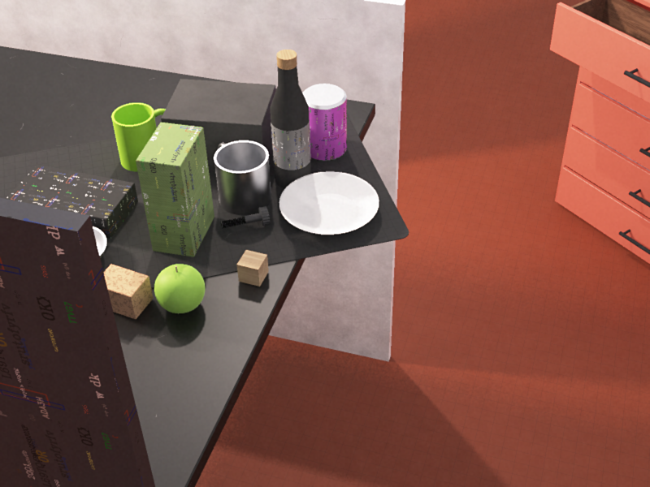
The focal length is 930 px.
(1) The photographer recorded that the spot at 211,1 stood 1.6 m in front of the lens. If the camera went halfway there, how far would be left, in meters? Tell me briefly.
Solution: That comes to 0.8 m.
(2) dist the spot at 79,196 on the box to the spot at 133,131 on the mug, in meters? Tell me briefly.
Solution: It comes to 0.12 m.
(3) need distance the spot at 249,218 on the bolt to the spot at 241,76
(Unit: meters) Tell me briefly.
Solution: I get 0.52 m.
